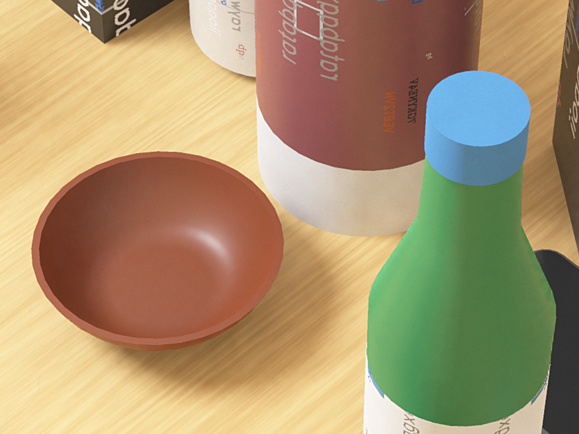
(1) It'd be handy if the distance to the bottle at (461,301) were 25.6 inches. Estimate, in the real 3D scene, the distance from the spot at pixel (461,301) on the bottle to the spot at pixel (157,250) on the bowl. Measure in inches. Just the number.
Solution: 9.8
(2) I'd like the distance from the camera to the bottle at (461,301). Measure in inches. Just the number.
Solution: 28.4
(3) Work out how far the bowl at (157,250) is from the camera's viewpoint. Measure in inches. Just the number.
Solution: 37.3
